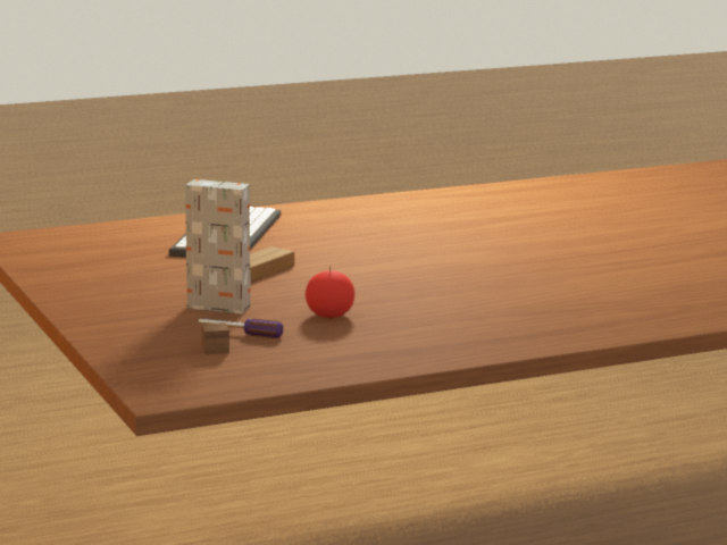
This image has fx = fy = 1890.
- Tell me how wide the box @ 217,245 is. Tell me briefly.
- 10 cm or so.
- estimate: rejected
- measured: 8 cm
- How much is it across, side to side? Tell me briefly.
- 8 cm wide.
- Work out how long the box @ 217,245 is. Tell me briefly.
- 17 cm end to end.
